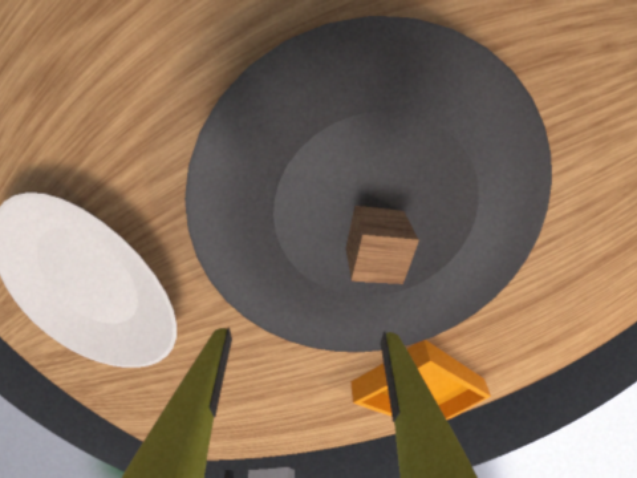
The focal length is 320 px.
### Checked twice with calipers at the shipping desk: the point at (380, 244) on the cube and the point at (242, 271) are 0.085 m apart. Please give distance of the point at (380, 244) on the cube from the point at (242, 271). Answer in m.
0.085

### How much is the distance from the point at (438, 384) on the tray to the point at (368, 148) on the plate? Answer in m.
0.266

